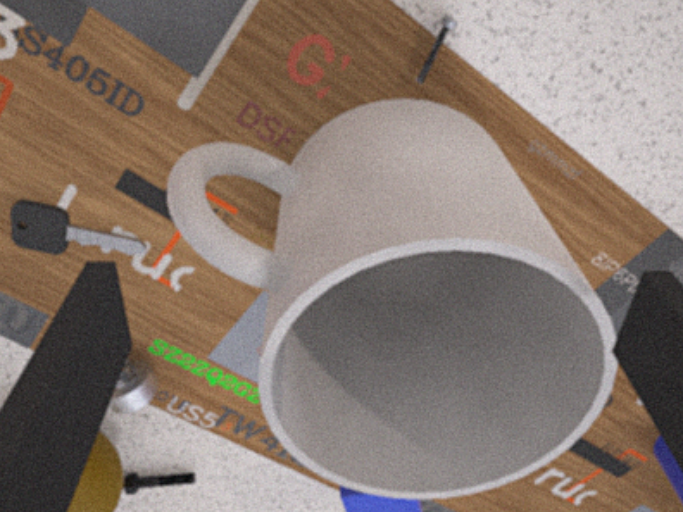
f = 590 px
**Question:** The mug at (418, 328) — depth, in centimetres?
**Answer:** ~23.2 cm

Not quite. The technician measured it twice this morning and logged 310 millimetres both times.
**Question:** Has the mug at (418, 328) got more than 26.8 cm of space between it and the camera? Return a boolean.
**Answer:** true

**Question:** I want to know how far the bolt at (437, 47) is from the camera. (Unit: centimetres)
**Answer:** ~25.4 cm

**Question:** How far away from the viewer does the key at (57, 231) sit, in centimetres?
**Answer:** ~30.1 cm

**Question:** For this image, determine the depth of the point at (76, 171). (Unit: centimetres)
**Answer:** ~28.7 cm

